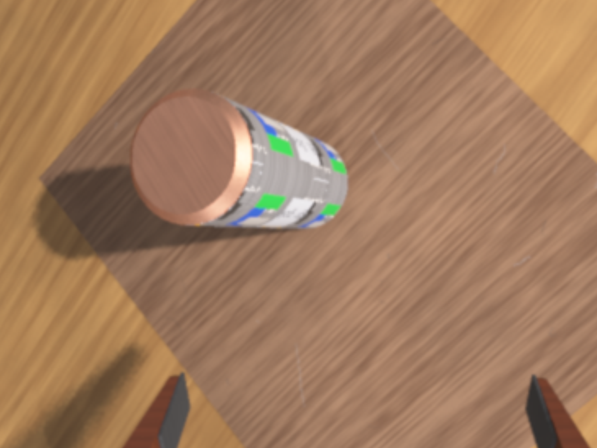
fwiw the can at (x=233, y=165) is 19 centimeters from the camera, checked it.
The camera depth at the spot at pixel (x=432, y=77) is 27.8 centimeters.
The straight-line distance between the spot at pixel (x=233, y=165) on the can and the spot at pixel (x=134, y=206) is 16.2 centimeters.
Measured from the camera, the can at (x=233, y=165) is 19 centimeters away.
